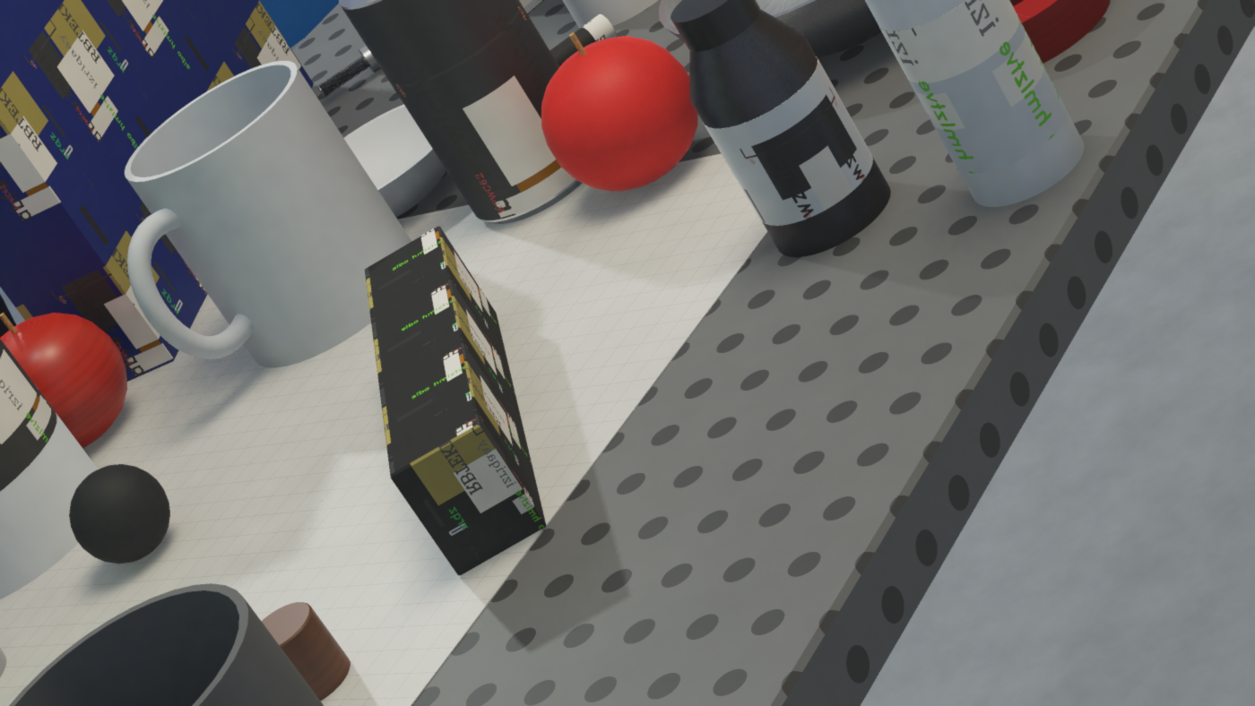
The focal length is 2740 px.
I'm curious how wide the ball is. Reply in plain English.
Around 3.9 cm, I'd say.
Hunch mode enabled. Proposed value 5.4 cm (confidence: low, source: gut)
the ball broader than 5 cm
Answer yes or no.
no
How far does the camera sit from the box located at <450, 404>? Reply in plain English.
Roughly 95.1 cm.
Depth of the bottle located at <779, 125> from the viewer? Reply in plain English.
Its depth is about 98.7 cm.
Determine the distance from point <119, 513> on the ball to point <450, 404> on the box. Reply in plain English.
~19.3 cm
